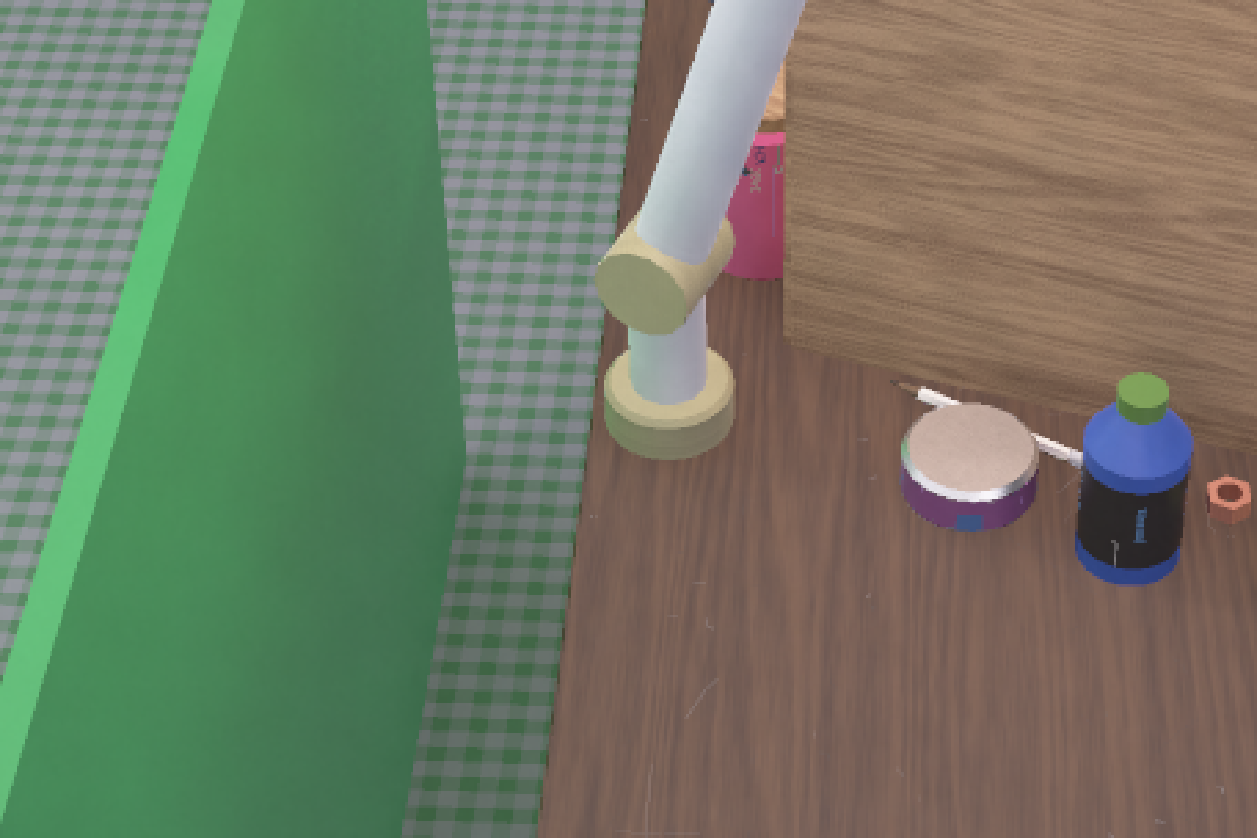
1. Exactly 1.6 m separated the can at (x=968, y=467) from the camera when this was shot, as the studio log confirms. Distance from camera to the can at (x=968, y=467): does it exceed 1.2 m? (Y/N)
Y
